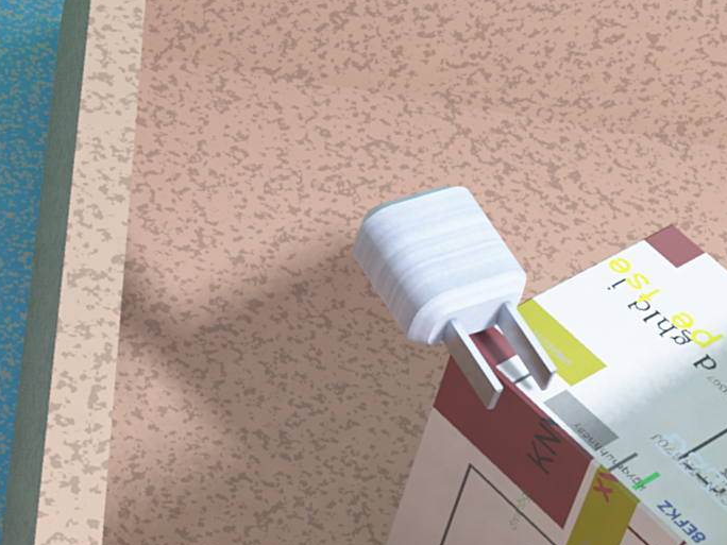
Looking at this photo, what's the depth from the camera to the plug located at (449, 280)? 52.2 cm
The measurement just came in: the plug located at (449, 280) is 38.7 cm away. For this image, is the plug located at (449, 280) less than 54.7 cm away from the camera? yes
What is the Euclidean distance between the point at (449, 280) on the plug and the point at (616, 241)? 12 cm
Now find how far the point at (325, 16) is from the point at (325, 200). 3.6 cm
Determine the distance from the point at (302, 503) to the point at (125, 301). 5.1 cm
